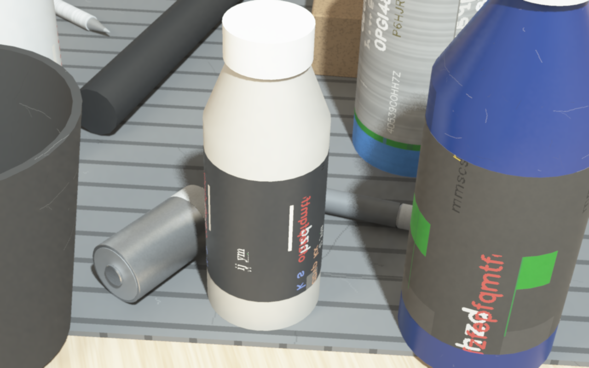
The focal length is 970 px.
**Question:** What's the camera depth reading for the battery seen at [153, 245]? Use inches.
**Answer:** 14.6 inches

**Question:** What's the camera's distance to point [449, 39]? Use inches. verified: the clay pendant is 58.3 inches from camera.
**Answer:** 16 inches

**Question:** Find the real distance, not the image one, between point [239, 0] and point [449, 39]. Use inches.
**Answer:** 8.3 inches

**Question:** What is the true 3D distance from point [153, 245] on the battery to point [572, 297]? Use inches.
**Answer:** 6.6 inches

